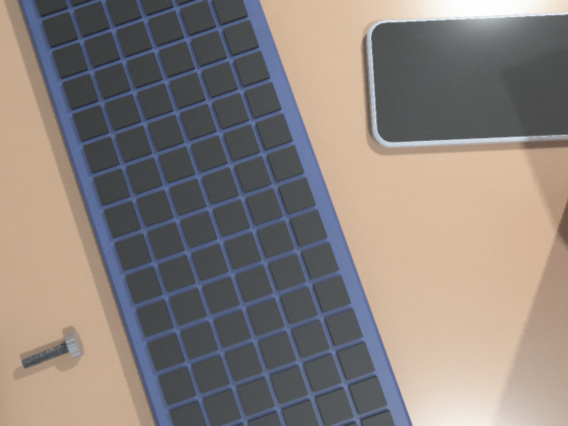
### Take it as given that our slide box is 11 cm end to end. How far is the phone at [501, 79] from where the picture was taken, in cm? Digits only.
44.1

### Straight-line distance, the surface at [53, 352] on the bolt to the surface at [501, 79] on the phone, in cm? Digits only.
29.4

